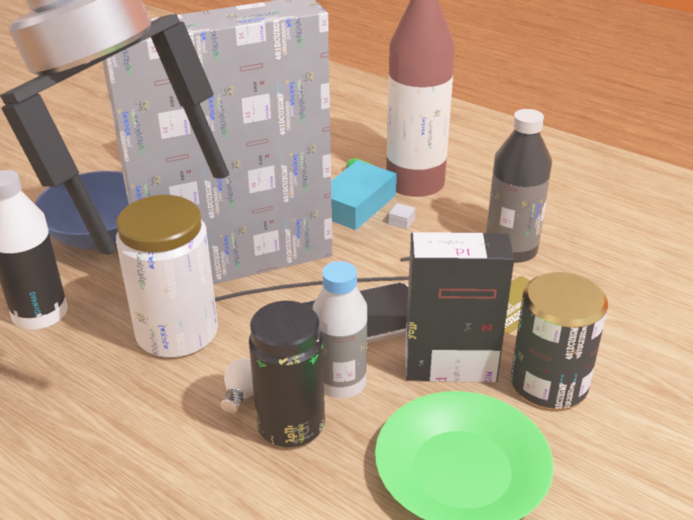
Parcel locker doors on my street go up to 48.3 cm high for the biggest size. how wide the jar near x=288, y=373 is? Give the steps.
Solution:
Depth ≈ 73.8 cm
Edges: (252, 375), (323, 372)
Size in the image = √((323 − 252)² + (375 − 372)²) = 71 px
Focal length ≈ 880 px
Real size = depth × size in the image ÷ focal length = 73.8 × 71 ÷ 880 = 6.0 cm
